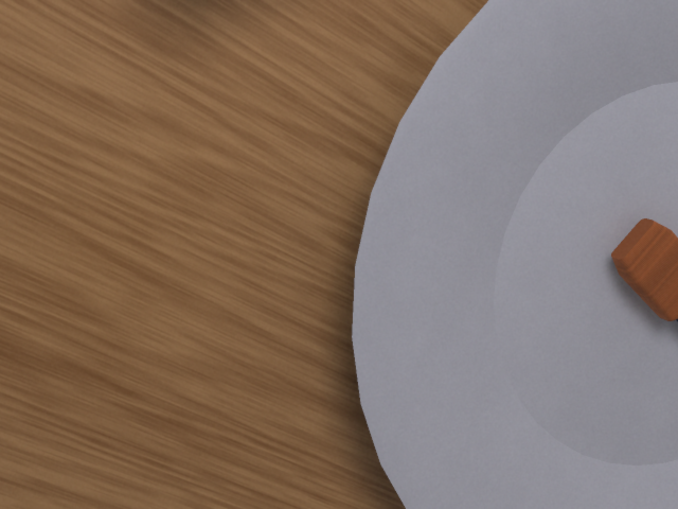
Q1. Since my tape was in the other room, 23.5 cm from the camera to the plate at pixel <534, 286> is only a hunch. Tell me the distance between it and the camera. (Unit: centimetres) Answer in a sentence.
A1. Relative to the camera, the plate at pixel <534, 286> sits at a depth of 20.2 cm.

